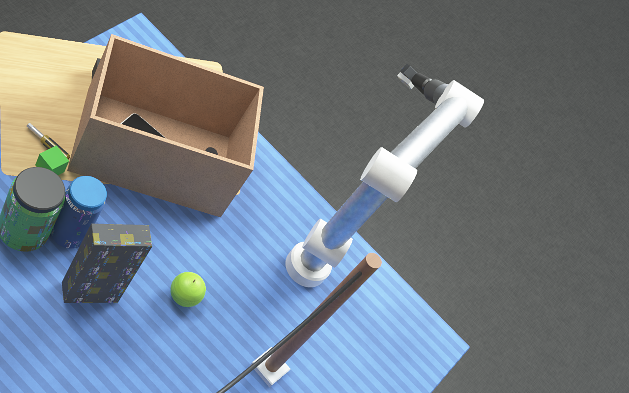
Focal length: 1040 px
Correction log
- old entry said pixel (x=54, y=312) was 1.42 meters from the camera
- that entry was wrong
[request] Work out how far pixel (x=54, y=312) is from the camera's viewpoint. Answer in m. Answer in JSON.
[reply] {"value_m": 1.74}
